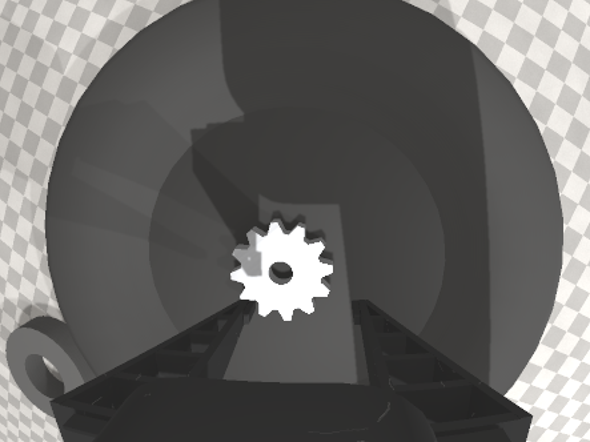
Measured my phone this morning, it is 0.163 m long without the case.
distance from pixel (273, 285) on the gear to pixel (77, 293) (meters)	0.103
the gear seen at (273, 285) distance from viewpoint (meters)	0.181
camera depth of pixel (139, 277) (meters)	0.194
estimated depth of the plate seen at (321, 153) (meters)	0.175
